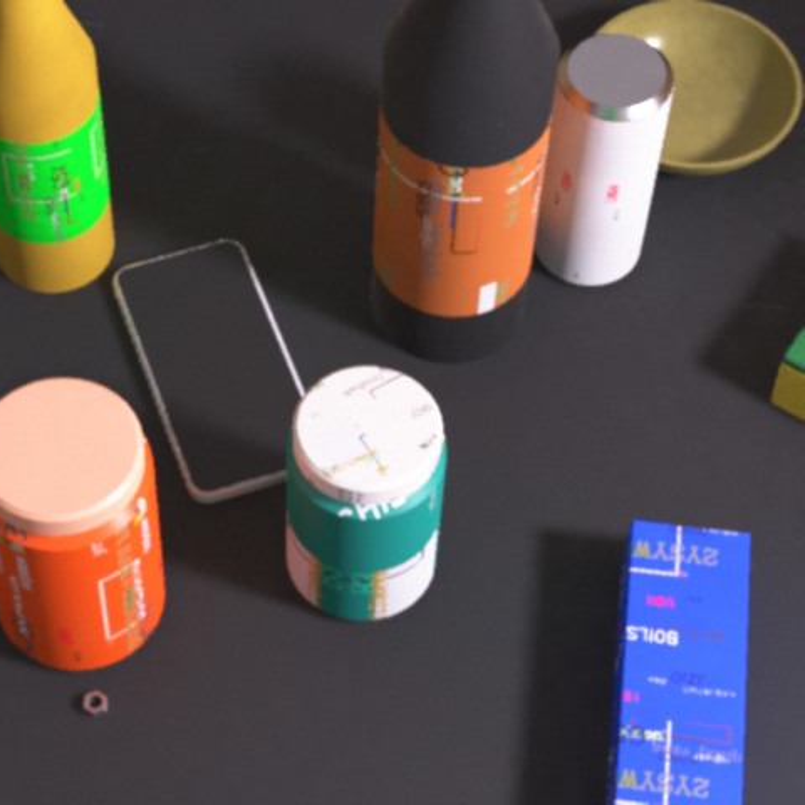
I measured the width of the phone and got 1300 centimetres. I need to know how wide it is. That 1300 centimetres doesn't fit this picture. I'd estimate 6.8 centimetres.
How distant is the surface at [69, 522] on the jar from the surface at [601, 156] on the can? 31.5 centimetres.
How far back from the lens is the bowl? 123.3 centimetres.
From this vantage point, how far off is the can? 107.8 centimetres.
